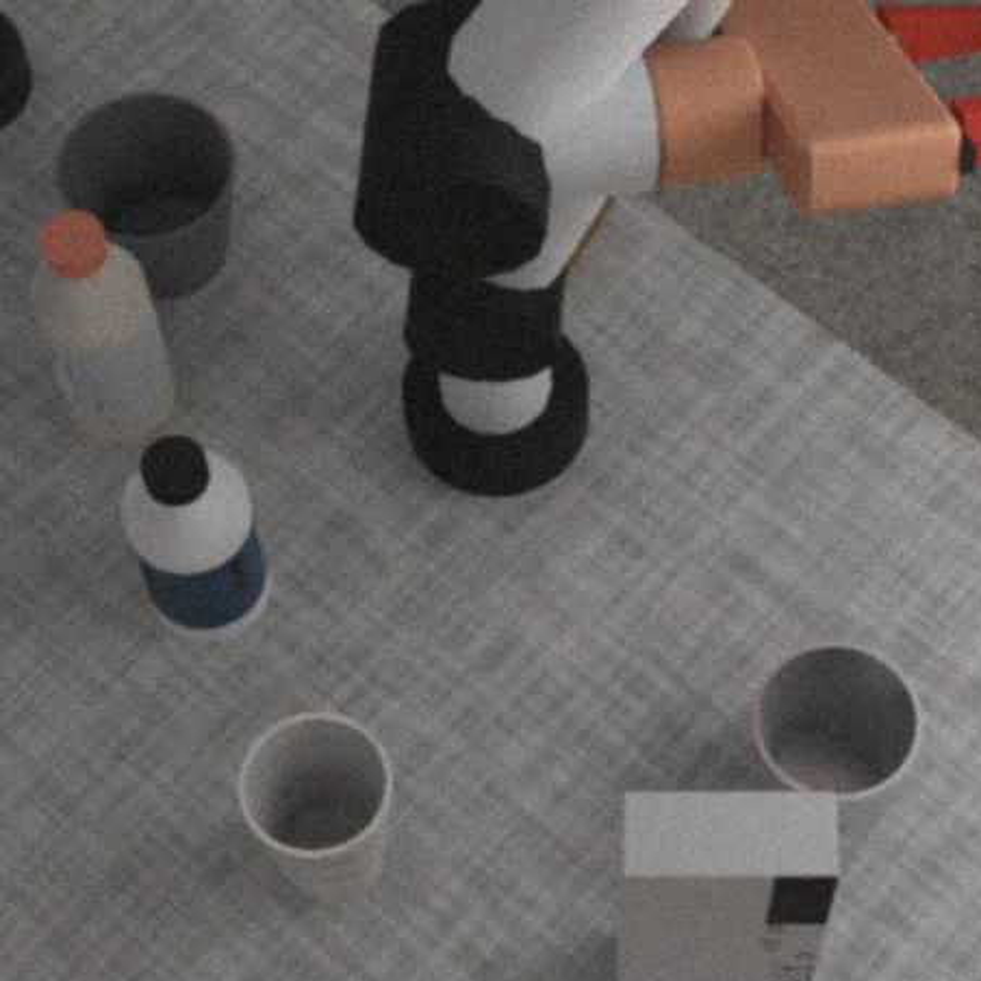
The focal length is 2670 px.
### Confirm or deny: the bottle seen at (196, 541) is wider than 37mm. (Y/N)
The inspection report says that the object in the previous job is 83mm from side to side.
Y.

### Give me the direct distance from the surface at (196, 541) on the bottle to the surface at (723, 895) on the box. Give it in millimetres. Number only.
309

